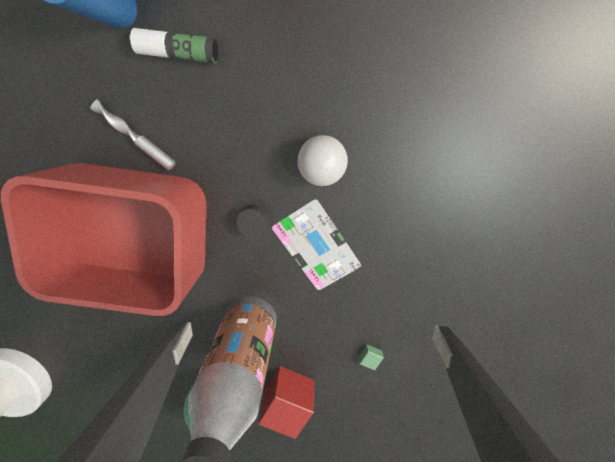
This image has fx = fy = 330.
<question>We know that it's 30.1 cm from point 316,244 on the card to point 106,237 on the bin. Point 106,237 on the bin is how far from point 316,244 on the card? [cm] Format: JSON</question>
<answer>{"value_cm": 30.1}</answer>
